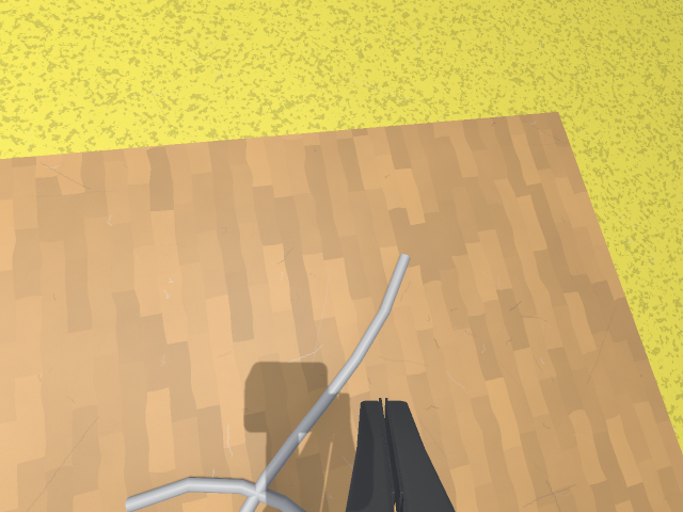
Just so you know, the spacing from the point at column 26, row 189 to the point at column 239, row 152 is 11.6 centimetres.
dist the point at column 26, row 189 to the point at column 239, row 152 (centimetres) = 11.6
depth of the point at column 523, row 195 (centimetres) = 27.2
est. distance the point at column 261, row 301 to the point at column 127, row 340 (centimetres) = 7.1
